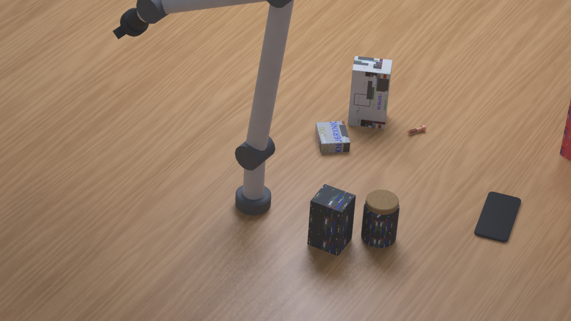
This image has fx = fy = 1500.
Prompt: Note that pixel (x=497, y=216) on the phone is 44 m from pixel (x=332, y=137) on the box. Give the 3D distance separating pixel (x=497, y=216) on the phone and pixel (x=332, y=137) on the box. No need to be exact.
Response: I think there's been a mix-up: it looks like 44 cm, not 44 m.

